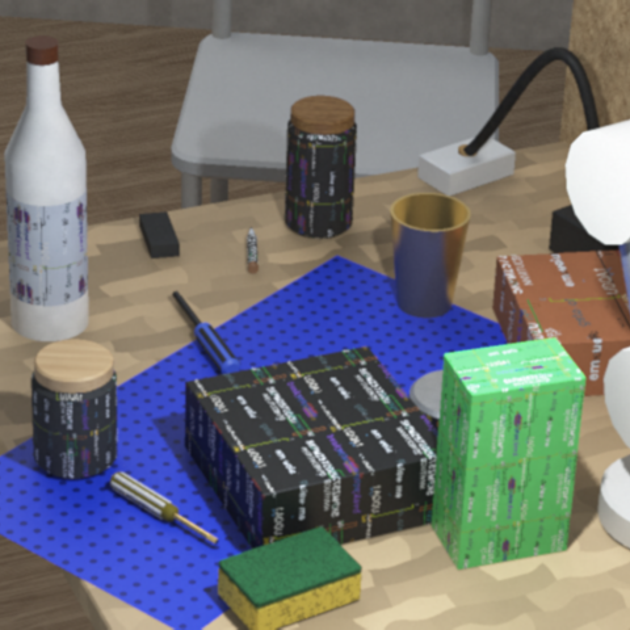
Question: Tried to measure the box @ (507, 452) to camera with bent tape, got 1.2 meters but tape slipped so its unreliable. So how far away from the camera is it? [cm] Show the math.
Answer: Real size ≈ 11.9 cm
Edge pixels: (437, 448), (577, 459)
Size in the image = √((577 - 437)² + (459 - 448)²) = 140 px
Focal length ≈ 2310 px
Distance = focal length × real size / size in the image = 2310 × 11.9 / 140 = 196.3 cm
